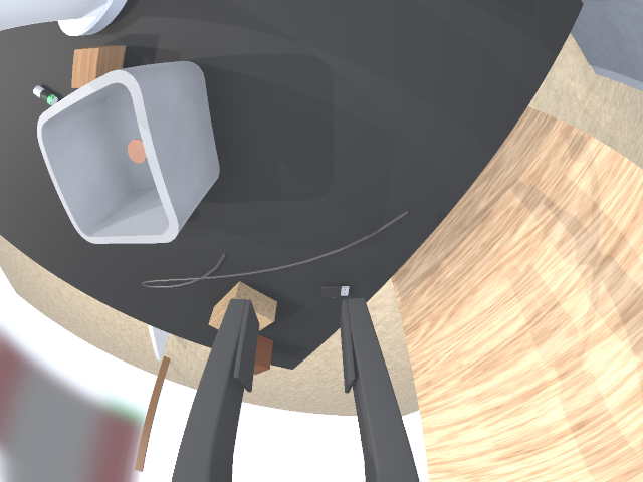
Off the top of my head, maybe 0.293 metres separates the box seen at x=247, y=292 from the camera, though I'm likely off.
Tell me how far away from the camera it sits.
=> 0.28 metres or so.
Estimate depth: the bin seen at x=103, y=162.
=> 0.157 metres or so.
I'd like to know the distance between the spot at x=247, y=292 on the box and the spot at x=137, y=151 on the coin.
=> Estimated: 0.194 metres.
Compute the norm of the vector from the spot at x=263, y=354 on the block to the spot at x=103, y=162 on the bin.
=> They're about 0.324 metres apart.
